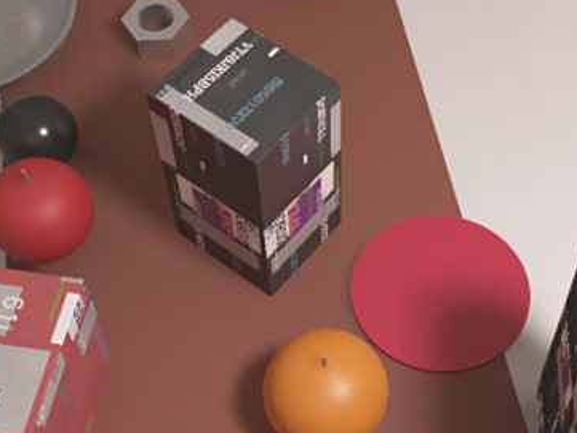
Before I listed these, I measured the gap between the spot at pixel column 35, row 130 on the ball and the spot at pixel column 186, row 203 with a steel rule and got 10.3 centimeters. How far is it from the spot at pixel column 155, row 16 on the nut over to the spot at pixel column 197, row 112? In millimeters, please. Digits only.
221
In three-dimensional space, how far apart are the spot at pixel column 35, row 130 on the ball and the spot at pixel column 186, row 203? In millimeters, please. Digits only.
103
